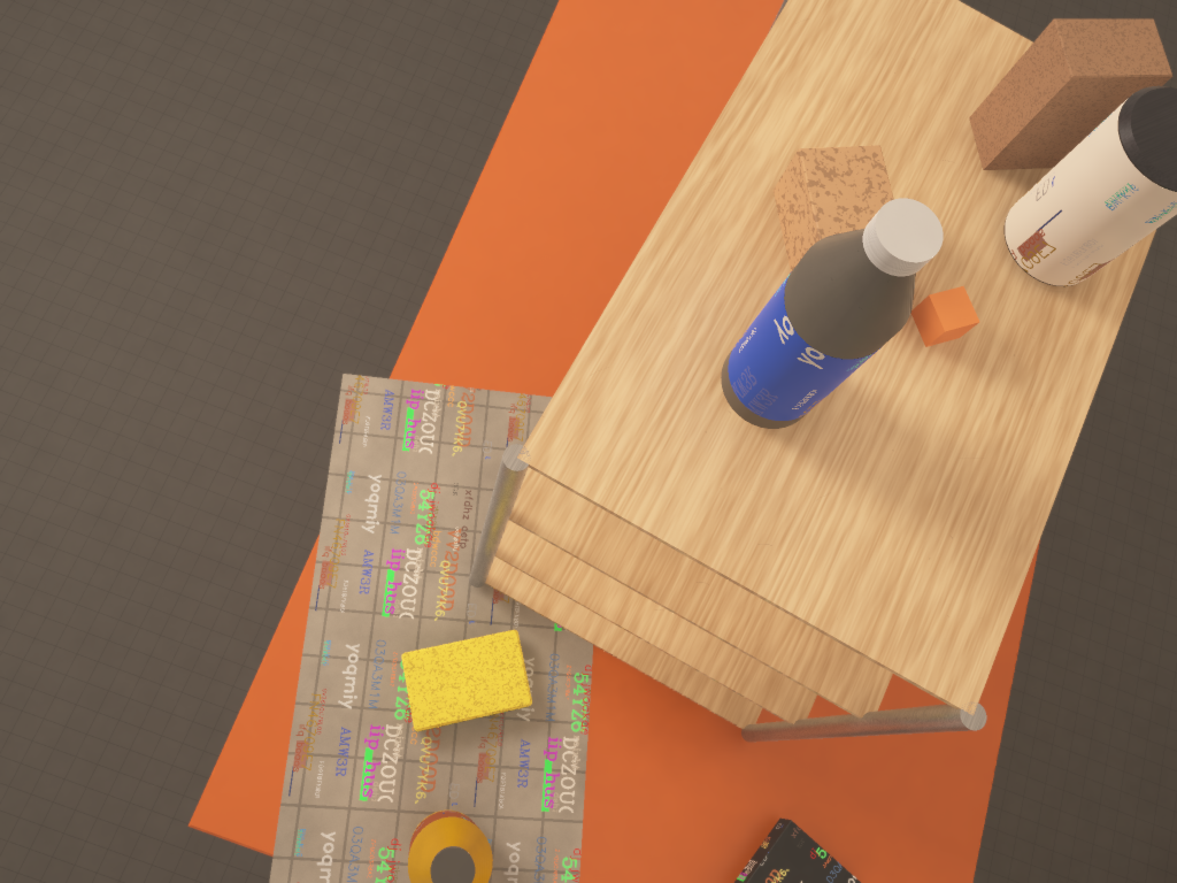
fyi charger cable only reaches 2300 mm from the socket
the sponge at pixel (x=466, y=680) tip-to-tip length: 102 mm
